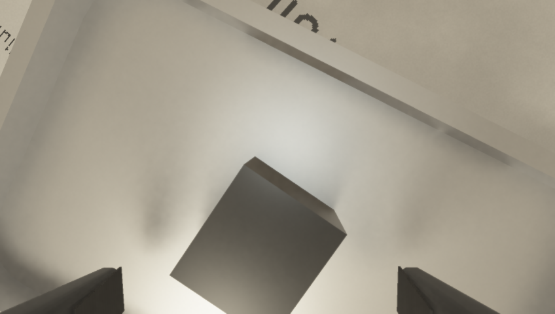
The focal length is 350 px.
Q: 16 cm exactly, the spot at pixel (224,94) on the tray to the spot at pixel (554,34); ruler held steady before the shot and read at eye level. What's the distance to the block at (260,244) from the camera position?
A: The depth is 13.6 cm.
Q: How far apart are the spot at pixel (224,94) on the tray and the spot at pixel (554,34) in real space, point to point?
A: No need to estimate: it's 16 cm.
